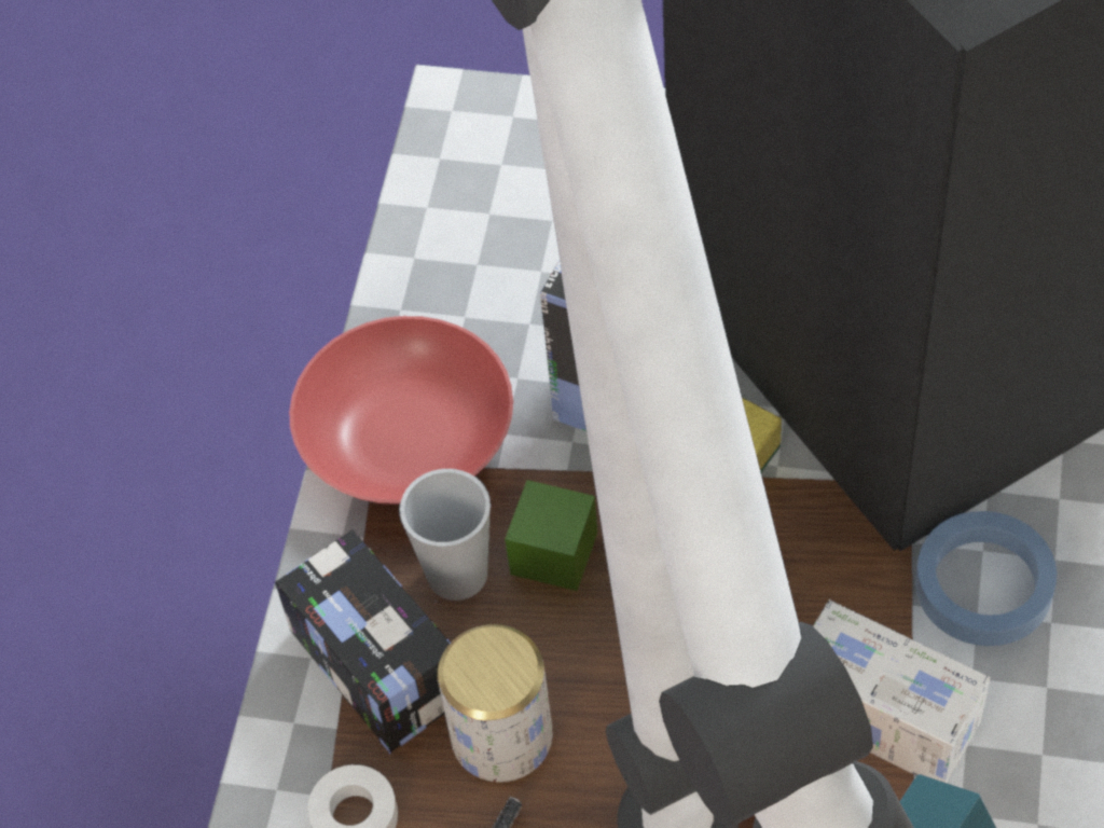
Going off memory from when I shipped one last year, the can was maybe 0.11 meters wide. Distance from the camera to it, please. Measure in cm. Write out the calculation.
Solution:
Real span ≈ 7.2 cm
Edge pixels: (446, 713), (547, 693)
Apparent span = √((547 - 446)² + (713 - 693)²) = 103 px
Focal length ≈ 2330 px
Depth = focal length · real span / apparent span = 2330 · 7.2 / 103 = 162.9 cm
